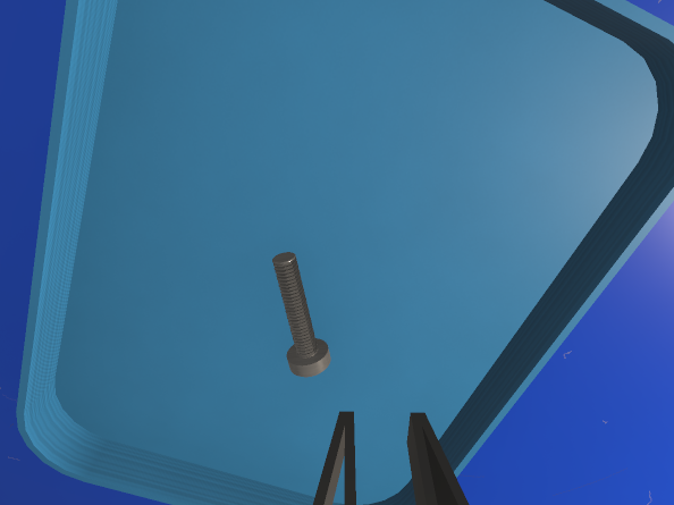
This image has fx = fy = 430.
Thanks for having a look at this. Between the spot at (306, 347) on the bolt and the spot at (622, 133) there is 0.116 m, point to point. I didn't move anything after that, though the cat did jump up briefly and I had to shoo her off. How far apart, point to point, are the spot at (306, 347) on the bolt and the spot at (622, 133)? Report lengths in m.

0.116 m.

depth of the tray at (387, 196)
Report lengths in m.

0.132 m.

